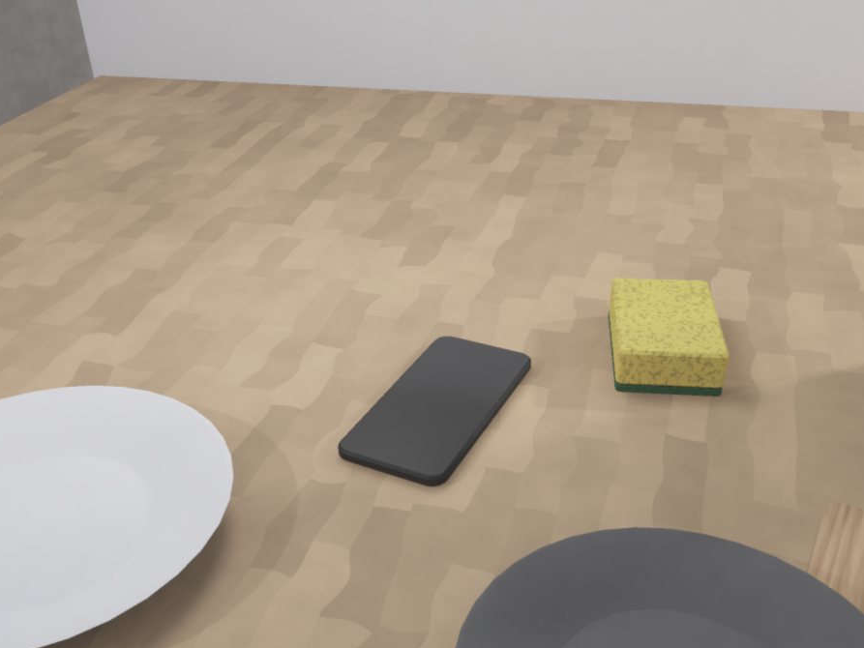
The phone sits 58.8 centimeters from the camera.
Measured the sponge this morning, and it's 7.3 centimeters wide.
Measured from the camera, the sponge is 59.8 centimeters away.
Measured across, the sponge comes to 7.3 centimeters.
